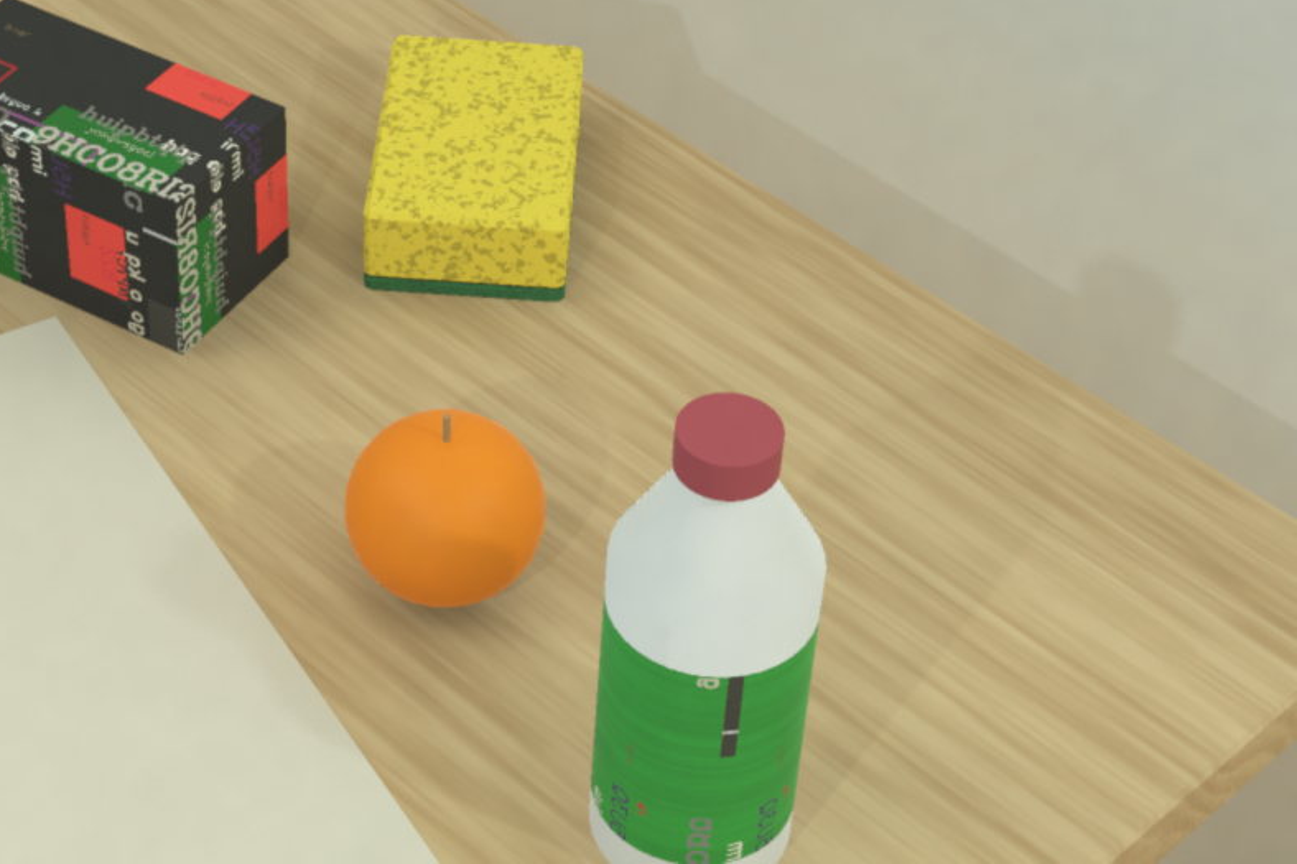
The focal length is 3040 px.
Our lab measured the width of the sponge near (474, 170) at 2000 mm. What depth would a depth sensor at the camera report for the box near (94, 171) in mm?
1057 mm
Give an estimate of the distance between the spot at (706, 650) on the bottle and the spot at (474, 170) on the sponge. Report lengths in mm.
320 mm
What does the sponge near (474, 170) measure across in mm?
I think there's been a mix-up: it looks like 74 mm, not 2000 mm.
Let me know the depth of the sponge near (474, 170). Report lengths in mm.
1117 mm
